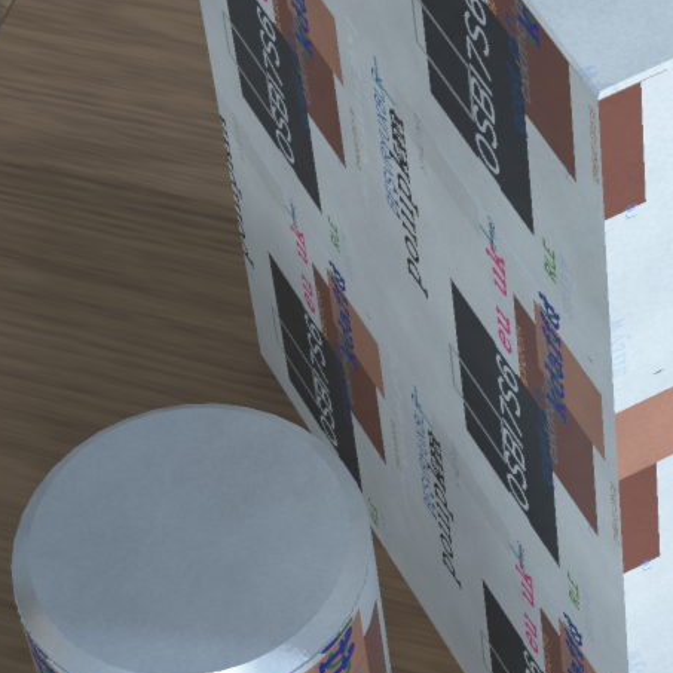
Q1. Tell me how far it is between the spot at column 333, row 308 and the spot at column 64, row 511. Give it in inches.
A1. 3.7

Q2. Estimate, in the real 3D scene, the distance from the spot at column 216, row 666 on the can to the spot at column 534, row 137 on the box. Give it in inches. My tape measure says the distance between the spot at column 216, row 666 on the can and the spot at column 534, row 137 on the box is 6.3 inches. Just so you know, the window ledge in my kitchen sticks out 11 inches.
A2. 6.3

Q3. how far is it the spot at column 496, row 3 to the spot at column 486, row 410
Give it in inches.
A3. 5.6

